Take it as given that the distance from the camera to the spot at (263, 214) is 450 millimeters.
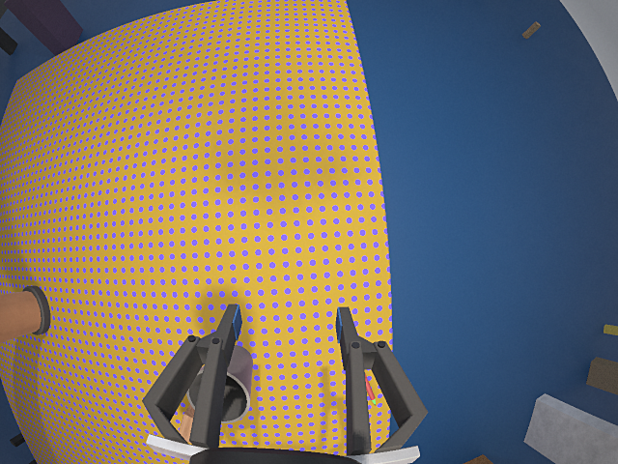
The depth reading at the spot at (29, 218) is 403 millimeters.
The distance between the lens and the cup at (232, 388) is 370 millimeters.
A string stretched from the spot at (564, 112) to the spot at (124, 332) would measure 3494 millimeters.
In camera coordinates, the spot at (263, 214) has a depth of 450 millimeters.
